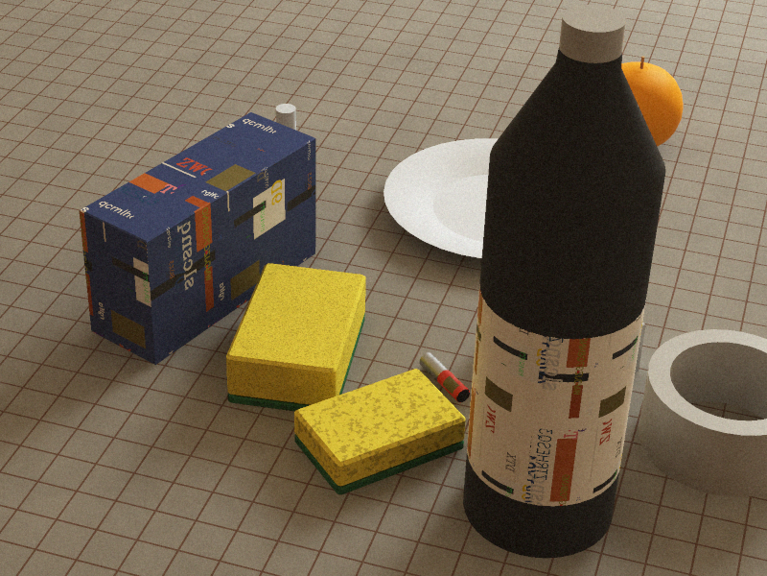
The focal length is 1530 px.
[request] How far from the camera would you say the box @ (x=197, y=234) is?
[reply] about 38.6 inches
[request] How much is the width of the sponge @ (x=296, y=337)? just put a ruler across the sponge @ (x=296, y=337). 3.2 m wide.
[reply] Roughly 3.2 inches. The 3.2 m figure must have the wrong number or unit.
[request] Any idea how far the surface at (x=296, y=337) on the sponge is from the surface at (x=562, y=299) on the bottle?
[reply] about 9.9 inches
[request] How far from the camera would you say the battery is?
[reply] about 38.6 inches
